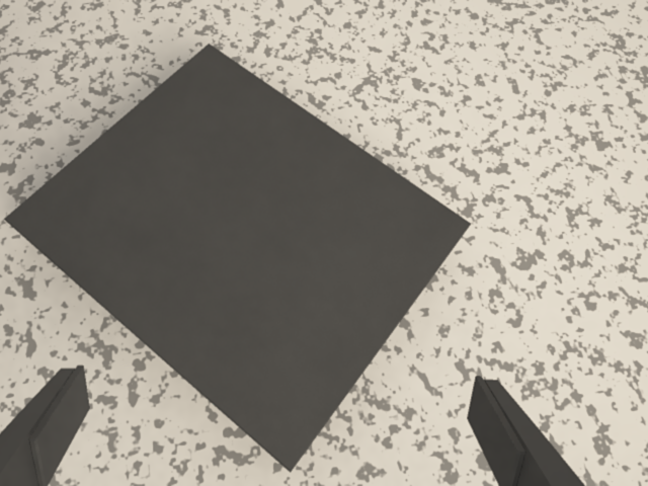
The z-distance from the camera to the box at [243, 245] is 24.6 cm.
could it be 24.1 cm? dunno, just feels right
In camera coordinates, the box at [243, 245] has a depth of 24.6 cm.
